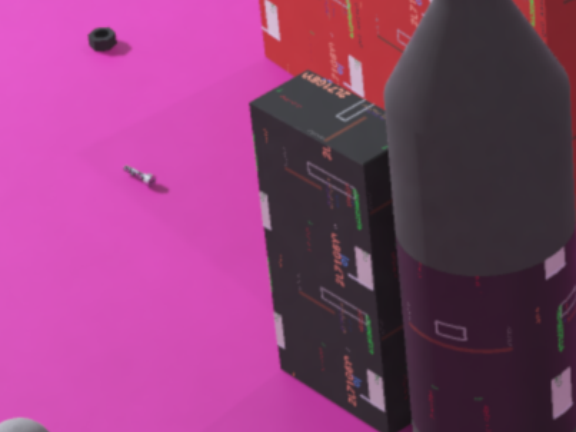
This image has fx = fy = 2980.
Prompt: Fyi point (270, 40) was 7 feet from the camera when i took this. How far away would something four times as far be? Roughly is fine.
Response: 28 feet

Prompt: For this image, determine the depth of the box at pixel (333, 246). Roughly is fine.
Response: 6 feet

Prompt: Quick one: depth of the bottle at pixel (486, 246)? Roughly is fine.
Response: 5 feet

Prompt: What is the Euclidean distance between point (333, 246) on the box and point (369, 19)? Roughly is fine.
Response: 1 foot

